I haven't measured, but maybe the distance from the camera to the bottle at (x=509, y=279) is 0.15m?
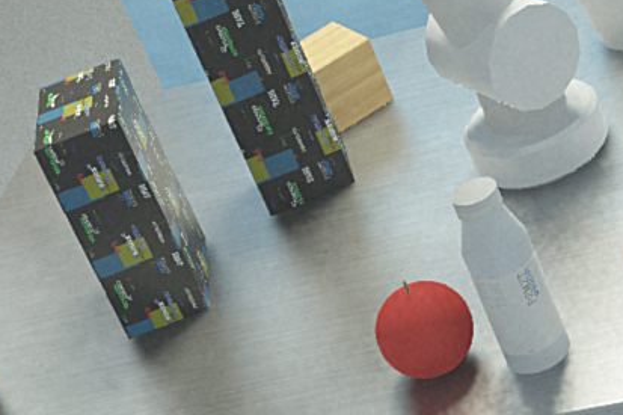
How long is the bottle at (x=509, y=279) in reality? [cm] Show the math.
Depth ≈ 133.6 cm
Edge pixels: (469, 180), (544, 369)
Span in pixels = sqrt((544 - 469)^2 + (369 - 180)^2) = 203 px
Focal length ≈ 2120 px
Physical span = depth * span in pixels / focal length = 133.6 * 203 / 2120 = 12.8 cm
